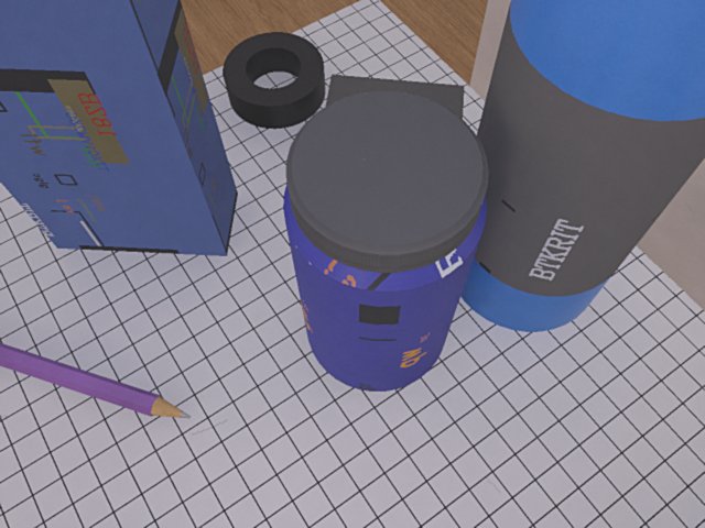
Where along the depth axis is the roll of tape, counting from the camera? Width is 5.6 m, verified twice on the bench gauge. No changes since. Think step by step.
5.6 m can't be right, so I'll go by the picture.
True size ≈ 5.6 cm
Edge pixels: (224, 83), (324, 77)
Size in the image = √((324 − 224)² + (83 − 77)²) = 100 px
Focal length ≈ 620 px
Distance = focal length × true size ÷ size in the image = 620 × 5.6 ÷ 100 = 34.7 cm
